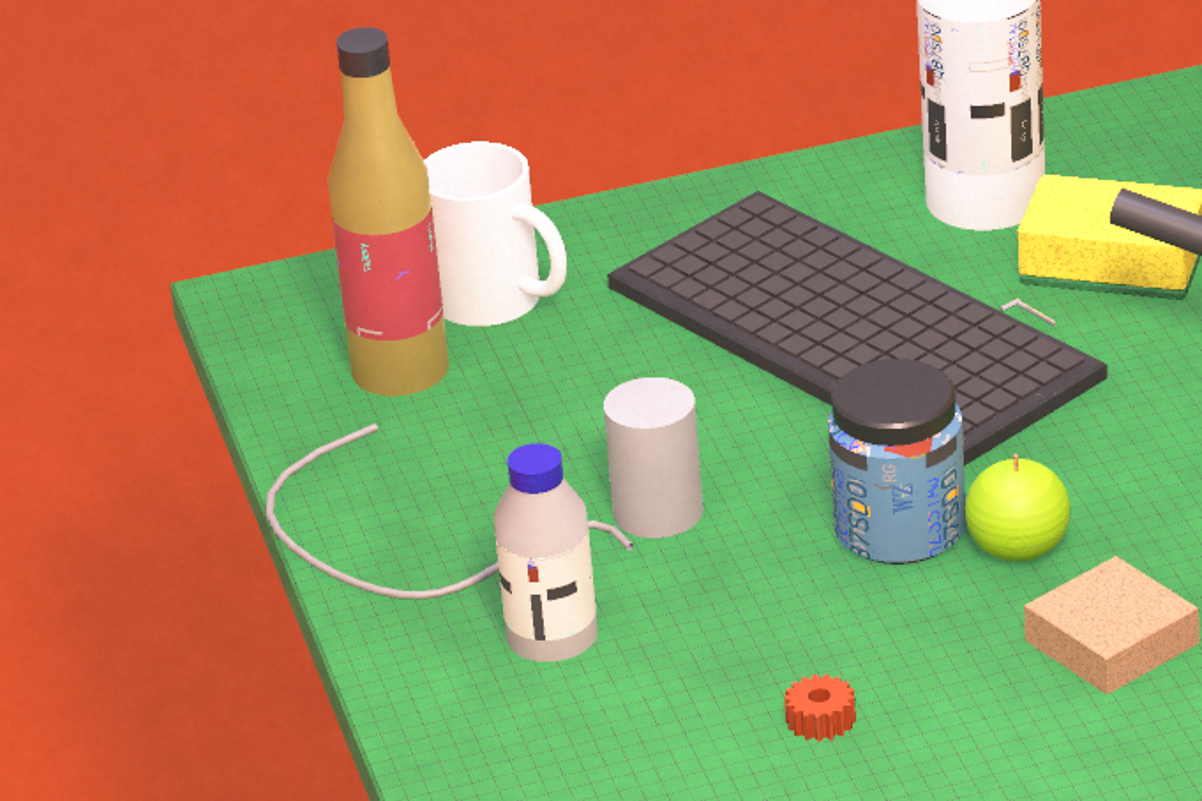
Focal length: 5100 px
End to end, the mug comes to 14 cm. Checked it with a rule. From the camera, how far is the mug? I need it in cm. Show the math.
Physical span ≈ 14.0 cm (given)
Edges: (487, 144), (509, 320)
Span in pixels = √((509 - 487)² + (320 - 144)²) = 177 px
Depth = focal length · physical span / span in pixels = 5100 · 14.0 / 177 = 403.4 cm
